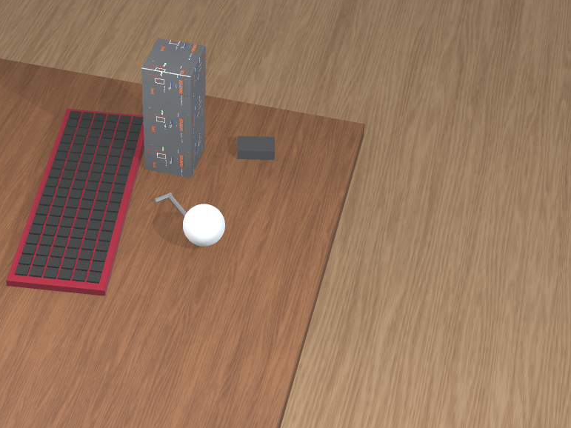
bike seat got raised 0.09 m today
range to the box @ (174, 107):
1.65 m
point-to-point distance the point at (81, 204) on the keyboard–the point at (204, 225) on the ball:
0.19 m
